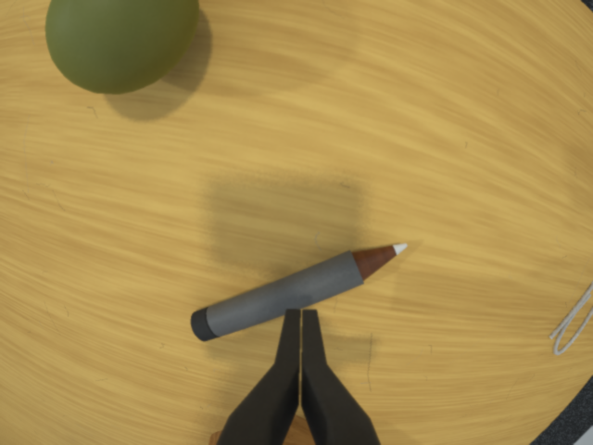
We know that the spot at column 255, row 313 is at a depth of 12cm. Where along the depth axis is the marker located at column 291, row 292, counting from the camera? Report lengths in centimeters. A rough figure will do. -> 12cm
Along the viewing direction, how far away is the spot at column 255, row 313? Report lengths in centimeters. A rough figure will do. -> 12cm
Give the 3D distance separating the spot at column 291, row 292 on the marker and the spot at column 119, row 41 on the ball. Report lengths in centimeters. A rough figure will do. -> 11cm
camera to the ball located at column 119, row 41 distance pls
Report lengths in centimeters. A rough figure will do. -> 6cm
